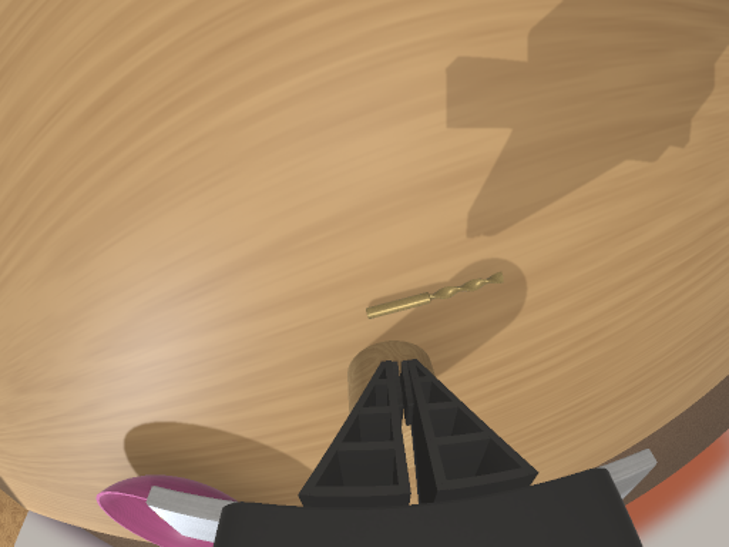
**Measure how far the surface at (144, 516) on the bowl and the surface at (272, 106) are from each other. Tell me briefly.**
roughly 37.9 centimeters

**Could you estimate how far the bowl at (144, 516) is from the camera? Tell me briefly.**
Estimated at 22.8 centimeters.

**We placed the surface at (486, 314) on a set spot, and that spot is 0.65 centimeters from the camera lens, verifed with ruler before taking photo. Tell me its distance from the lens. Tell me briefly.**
0.65 centimeters can't be right. It looks like about 15.7 centimeters.

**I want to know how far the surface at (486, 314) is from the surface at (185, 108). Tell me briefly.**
Looks like 15.9 centimeters.

